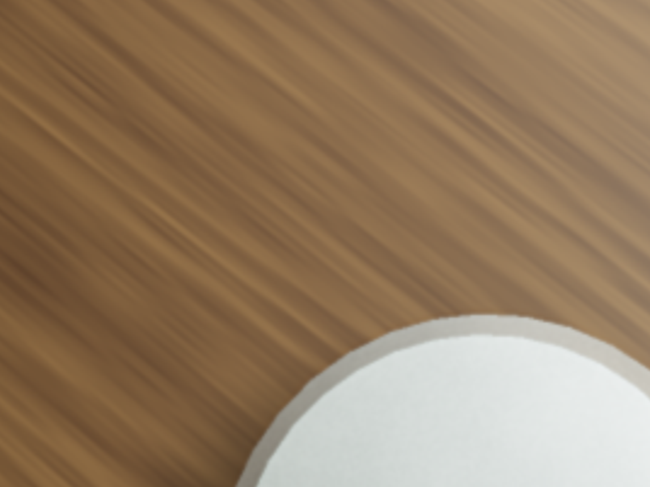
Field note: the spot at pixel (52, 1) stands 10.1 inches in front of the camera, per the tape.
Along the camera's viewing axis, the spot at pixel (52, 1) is 10.1 inches out.
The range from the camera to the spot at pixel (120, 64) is 9.9 inches.
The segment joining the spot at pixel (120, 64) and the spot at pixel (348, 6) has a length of 1.7 inches.
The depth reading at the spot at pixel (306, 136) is 9.5 inches.
